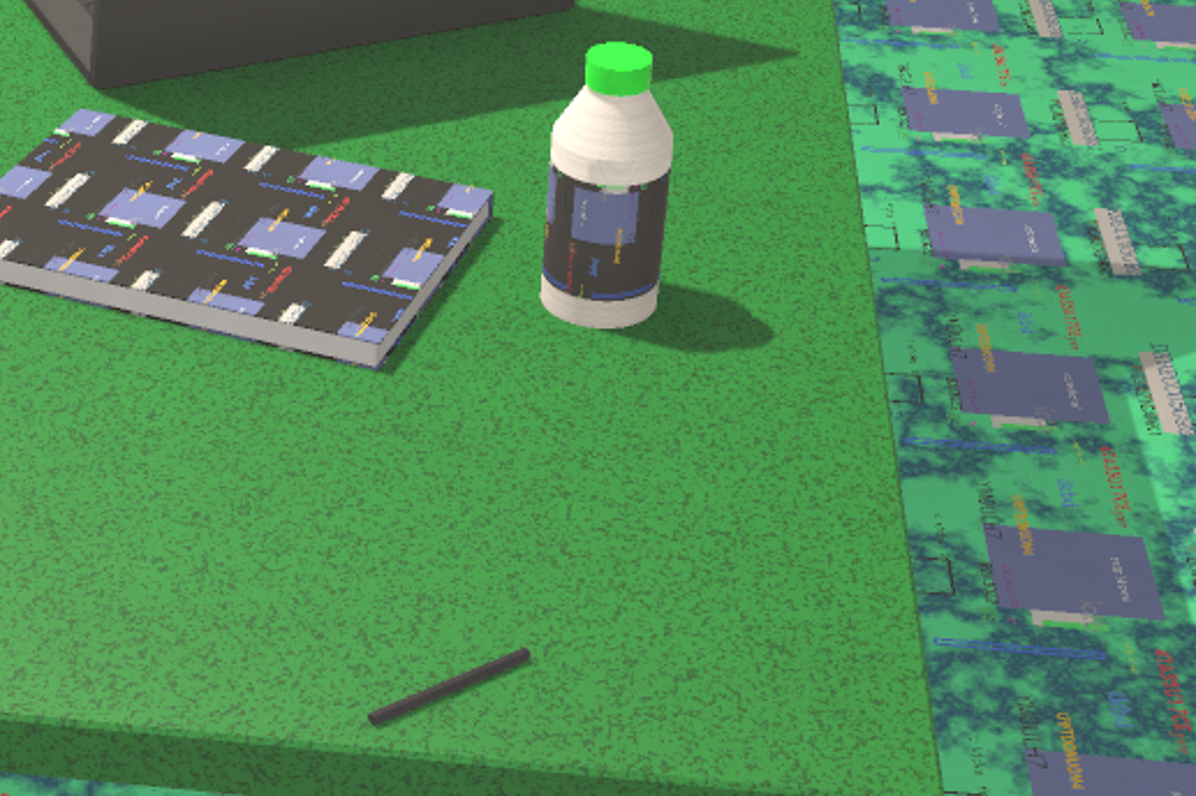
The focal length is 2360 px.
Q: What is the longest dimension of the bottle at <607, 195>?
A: about 135 mm
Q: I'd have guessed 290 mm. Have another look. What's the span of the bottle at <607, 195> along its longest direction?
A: about 135 mm
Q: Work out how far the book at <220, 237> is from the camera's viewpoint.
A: about 1165 mm
